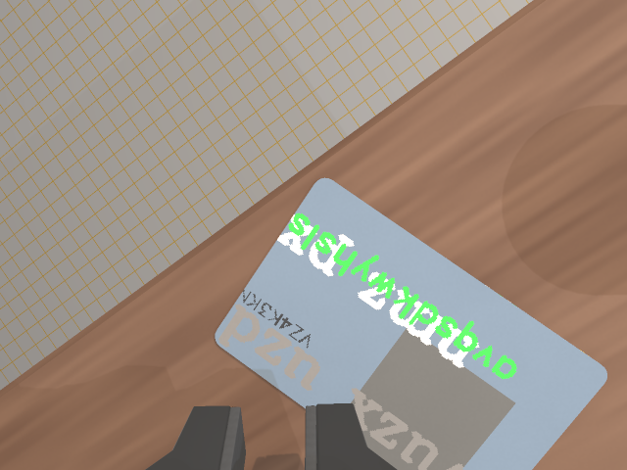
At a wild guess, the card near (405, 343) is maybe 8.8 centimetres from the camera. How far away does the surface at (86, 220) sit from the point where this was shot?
113.8 centimetres.
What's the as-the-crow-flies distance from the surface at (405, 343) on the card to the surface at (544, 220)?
4.5 centimetres.
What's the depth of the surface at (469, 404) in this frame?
13.3 centimetres.
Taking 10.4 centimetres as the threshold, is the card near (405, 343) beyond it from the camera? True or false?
True.
